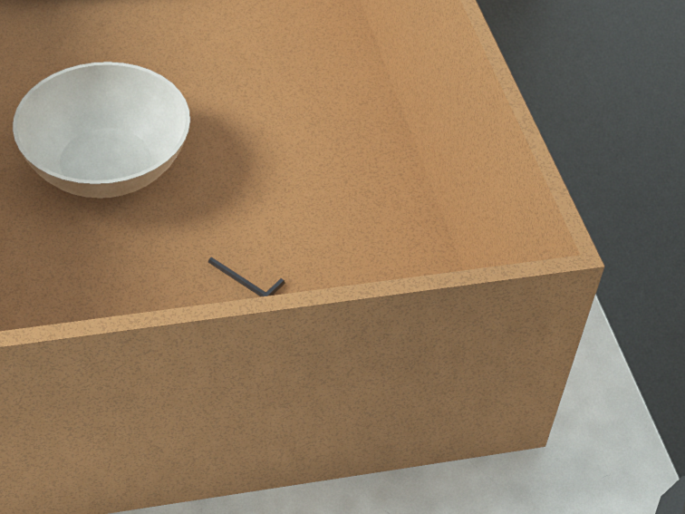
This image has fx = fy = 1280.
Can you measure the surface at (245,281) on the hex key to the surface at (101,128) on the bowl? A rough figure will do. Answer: 18 cm
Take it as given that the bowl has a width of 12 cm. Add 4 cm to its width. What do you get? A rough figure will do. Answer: 16 cm
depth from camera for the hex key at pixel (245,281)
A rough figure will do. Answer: 83 cm
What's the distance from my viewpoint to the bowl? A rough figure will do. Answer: 93 cm
